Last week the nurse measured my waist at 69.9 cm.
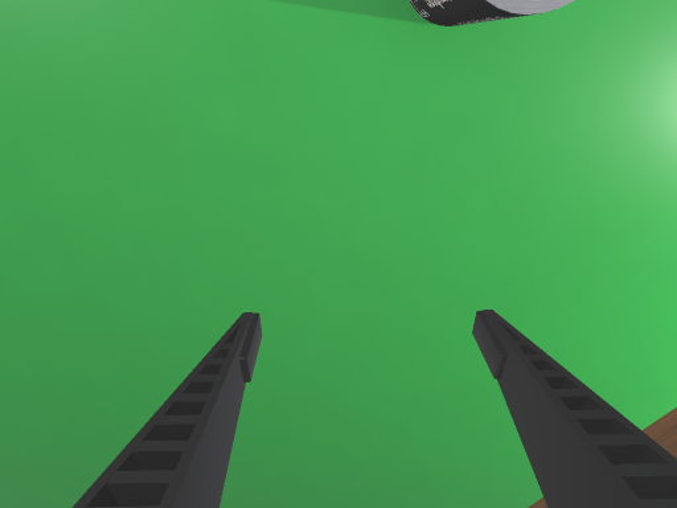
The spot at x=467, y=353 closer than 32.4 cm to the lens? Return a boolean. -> false
